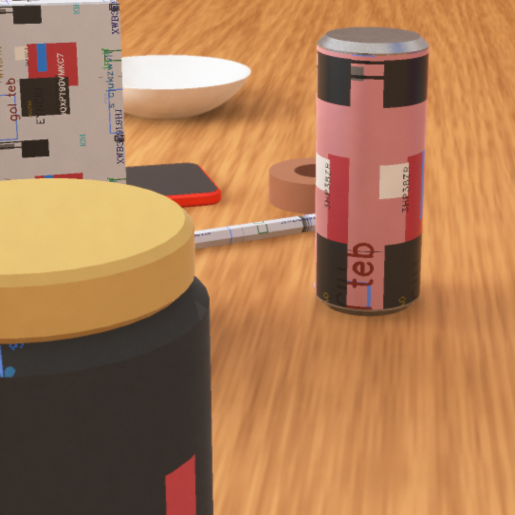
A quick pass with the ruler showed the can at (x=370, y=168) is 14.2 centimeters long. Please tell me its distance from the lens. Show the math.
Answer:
Physical size = 14.2 cm, as given
Edge pixels: (369, 315), (373, 27)
Size in the image = √((373 − 369)² + (315 − 27)²) = 288 px
Focal length ≈ 1290 px
Depth = focal length × physical size ÷ size in the image = 1290 × 14.2 ÷ 288 = 63.6 cm
